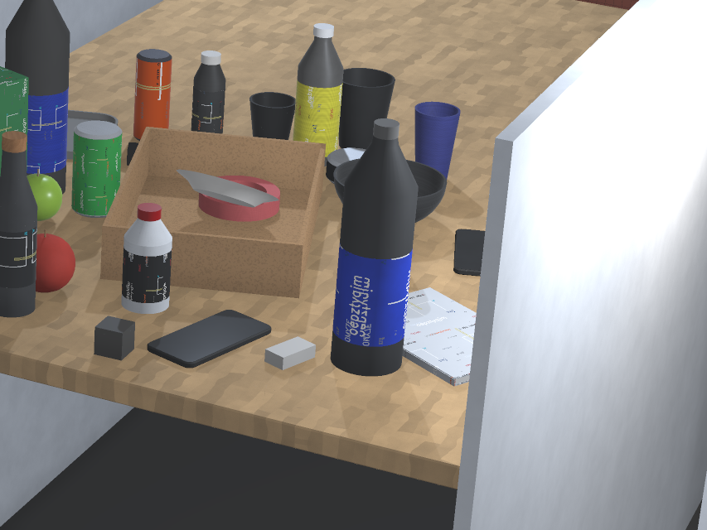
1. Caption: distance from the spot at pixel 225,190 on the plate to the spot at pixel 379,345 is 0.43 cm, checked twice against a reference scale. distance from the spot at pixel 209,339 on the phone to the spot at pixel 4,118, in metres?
around 0.39 meters
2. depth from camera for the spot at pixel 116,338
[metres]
around 2.77 meters
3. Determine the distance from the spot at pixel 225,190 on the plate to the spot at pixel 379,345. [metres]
0.43 cm can't be right. It looks like about 0.43 meters.
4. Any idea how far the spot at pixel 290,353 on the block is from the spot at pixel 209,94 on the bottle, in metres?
around 0.77 meters
